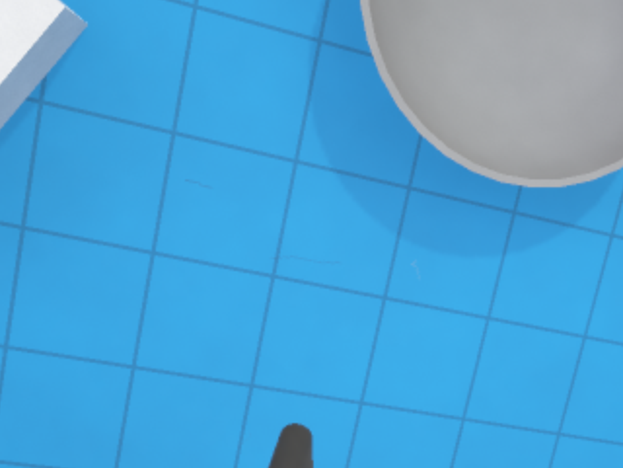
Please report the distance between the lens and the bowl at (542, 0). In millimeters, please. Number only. 306
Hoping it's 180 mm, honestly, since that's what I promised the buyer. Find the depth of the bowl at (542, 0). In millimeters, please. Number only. 306
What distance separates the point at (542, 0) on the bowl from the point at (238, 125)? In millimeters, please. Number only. 137
